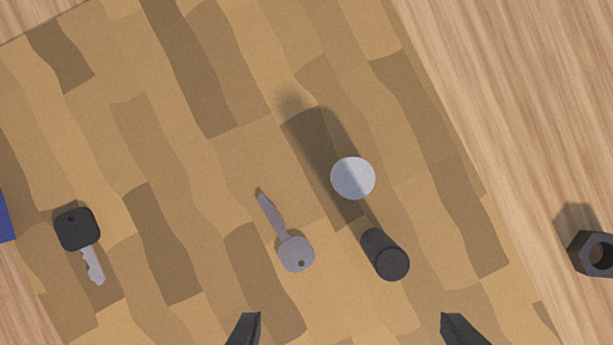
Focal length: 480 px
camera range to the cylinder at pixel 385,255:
23cm
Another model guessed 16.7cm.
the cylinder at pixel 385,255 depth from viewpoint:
23cm
